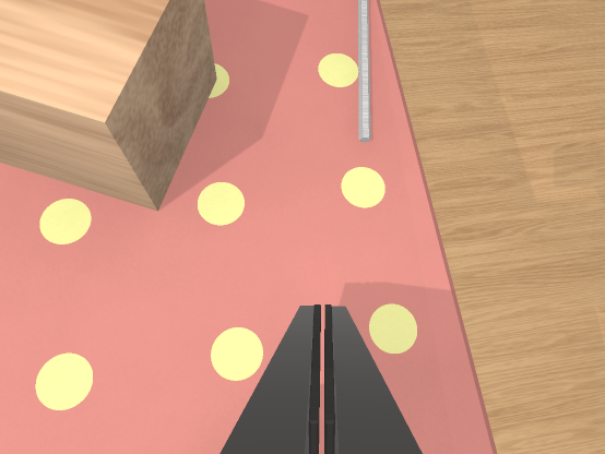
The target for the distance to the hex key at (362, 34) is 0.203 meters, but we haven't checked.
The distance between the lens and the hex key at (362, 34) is 0.157 meters.
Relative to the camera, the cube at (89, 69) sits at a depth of 0.095 meters.
